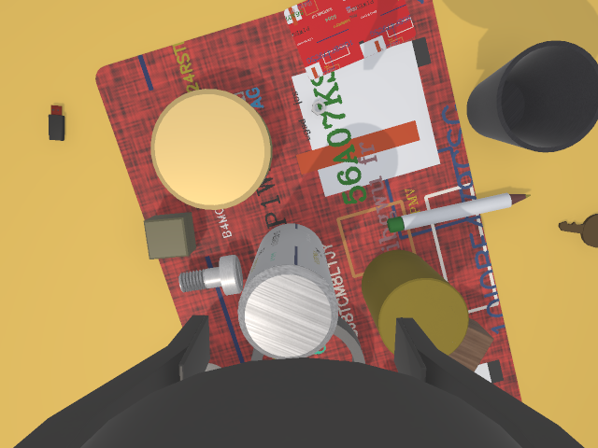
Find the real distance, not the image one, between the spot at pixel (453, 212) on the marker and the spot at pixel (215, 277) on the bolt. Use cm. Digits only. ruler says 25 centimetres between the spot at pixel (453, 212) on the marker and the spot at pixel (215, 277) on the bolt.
25
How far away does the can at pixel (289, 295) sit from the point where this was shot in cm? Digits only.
30.7
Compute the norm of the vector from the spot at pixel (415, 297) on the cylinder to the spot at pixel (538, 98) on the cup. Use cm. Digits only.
22.8
